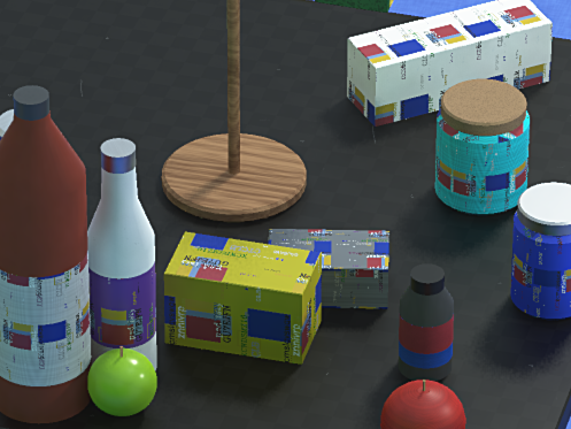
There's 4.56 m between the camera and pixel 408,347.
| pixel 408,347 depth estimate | 4.56 m. |
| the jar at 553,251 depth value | 4.61 m. |
